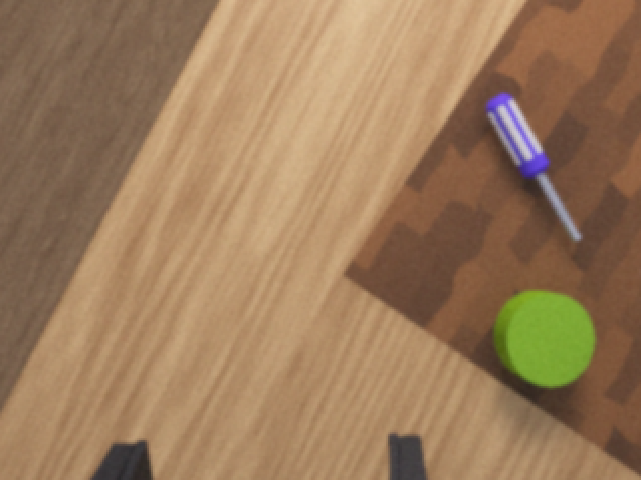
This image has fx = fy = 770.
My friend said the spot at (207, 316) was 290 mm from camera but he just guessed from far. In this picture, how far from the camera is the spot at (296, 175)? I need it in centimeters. 39.8
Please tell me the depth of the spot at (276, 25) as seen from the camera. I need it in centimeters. 39.7
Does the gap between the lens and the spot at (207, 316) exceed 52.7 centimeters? Nope
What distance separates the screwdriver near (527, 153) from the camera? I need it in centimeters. 39
